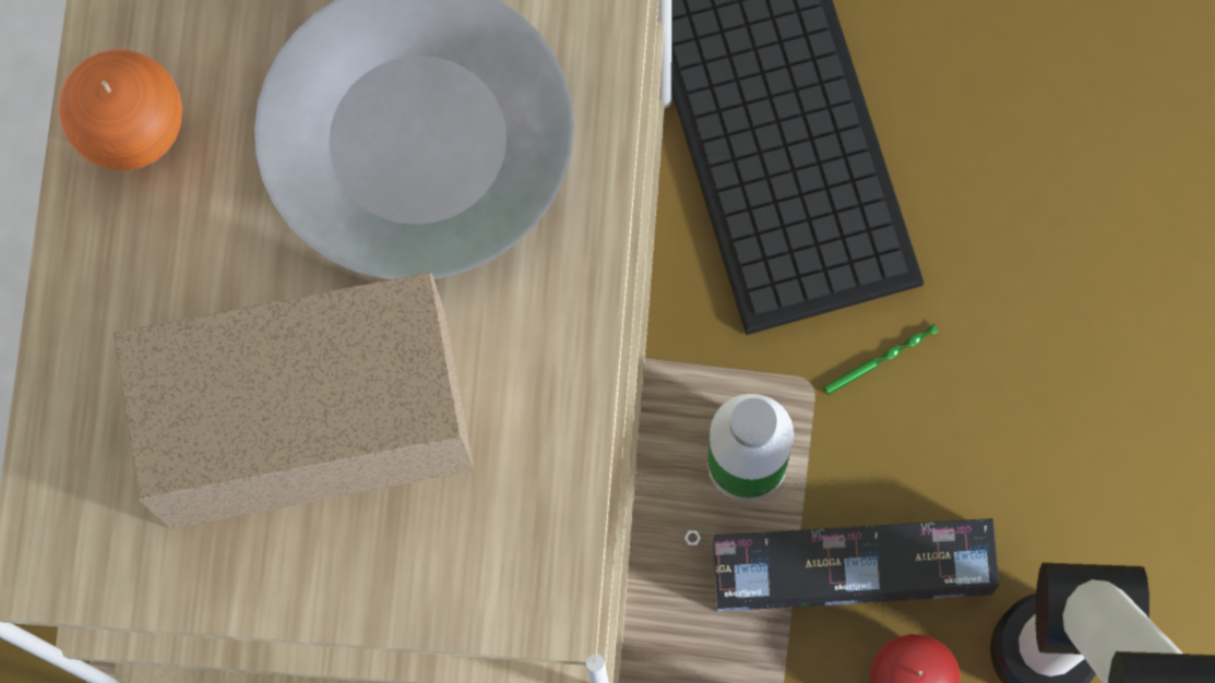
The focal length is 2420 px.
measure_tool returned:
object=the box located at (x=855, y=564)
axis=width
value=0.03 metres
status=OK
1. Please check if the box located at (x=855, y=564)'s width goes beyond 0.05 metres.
no
